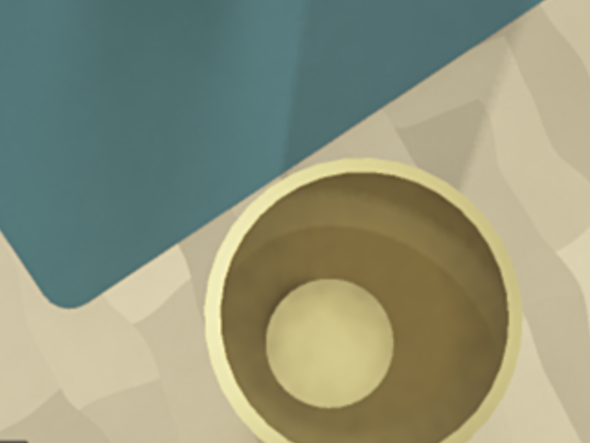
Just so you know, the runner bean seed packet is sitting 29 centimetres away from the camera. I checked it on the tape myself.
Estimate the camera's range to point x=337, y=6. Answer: approximately 30.1 centimetres
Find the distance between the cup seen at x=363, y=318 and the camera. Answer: approximately 27.5 centimetres
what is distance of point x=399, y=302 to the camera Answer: approximately 25.7 centimetres
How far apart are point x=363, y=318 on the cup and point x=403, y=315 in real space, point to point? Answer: approximately 2 centimetres
